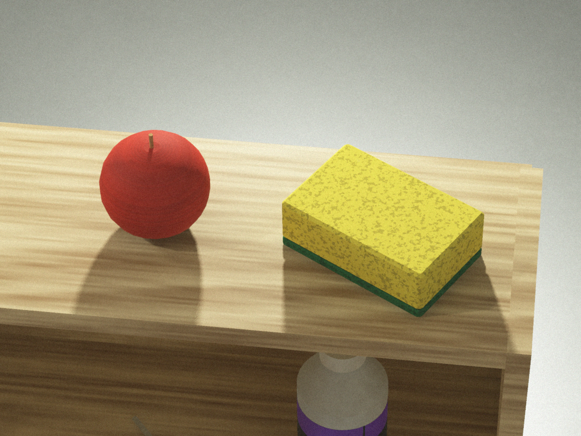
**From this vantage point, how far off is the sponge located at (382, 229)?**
1.22 meters

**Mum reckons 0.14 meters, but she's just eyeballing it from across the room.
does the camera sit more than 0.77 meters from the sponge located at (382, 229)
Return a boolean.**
true

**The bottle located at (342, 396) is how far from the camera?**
1.31 meters

